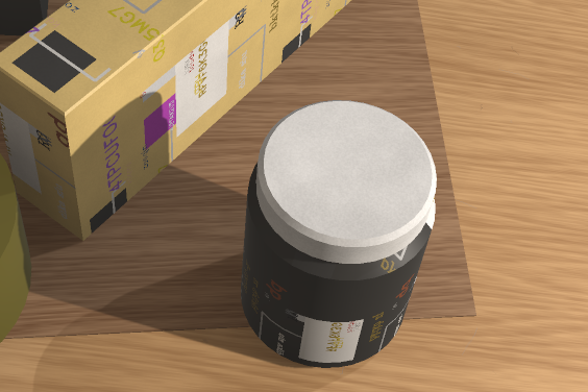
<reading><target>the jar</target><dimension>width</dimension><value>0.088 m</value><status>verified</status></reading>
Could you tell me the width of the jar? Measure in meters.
0.088
